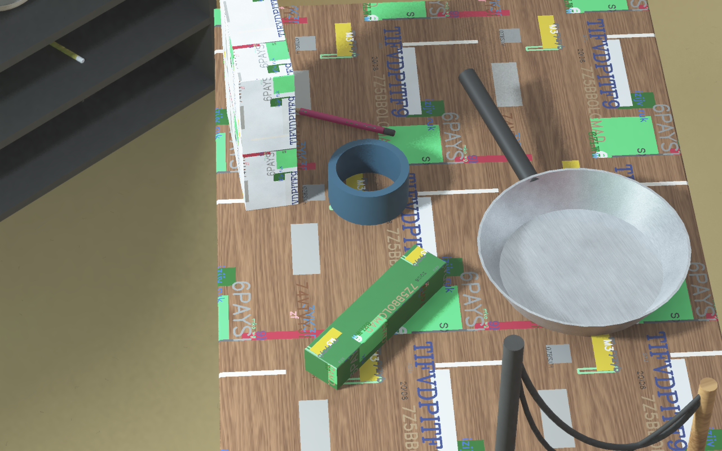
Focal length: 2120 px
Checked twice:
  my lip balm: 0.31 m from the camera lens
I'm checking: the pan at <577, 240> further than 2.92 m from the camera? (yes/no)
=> no
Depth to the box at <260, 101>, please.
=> It's roughly 2.35 m from the lens.
